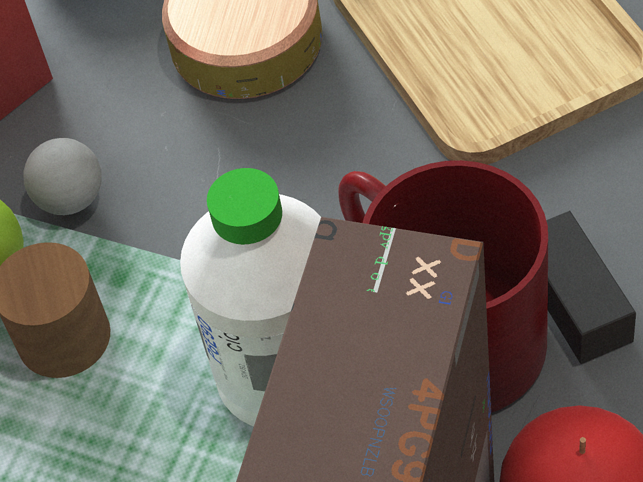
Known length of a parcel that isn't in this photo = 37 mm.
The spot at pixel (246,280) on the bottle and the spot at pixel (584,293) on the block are 176 mm apart.
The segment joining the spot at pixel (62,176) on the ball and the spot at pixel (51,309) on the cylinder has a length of 90 mm.
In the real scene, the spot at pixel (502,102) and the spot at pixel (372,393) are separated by 351 mm, point to point.
